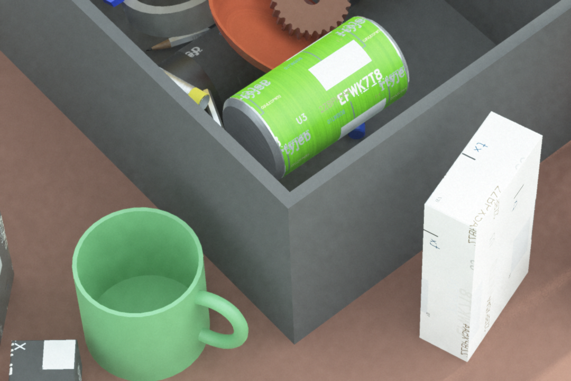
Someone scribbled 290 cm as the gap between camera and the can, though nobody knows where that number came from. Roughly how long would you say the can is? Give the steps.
Distance from the camera: about 163.1 cm
Endpoints: (242, 146), (395, 43)
Size in pixels = sqrt((395 - 242)^2 + (146 - 43)^2) = 184 px
Focal length: about 2350 px
Real size = distance from the camera * size in pixels / focal length = 163.1 * 184 / 2350 = 12.8 cm
